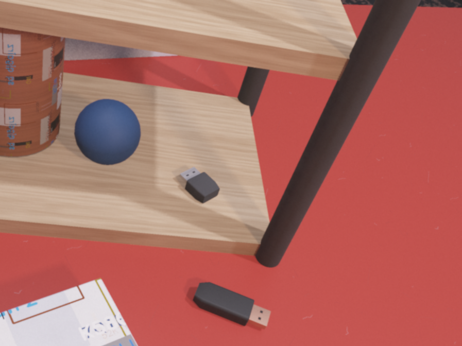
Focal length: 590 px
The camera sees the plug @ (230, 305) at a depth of 36.3 cm.
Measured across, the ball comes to 4.4 cm.
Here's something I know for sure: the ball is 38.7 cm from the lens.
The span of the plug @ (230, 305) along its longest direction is 4.9 cm.
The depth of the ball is 38.7 cm.
